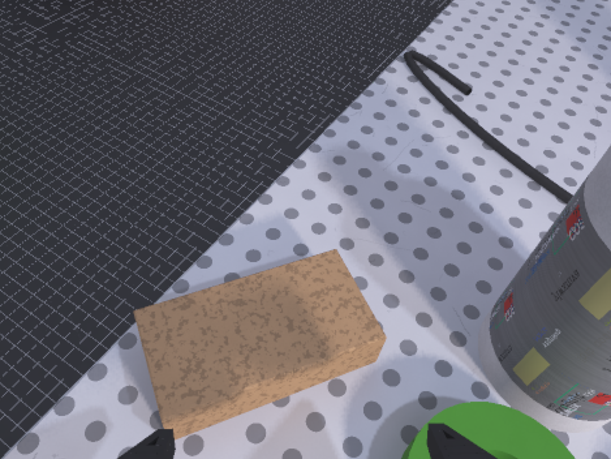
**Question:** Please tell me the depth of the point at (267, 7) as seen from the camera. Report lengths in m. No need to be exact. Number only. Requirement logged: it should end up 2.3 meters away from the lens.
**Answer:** 2.03

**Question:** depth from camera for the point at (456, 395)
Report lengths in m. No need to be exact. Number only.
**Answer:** 0.22

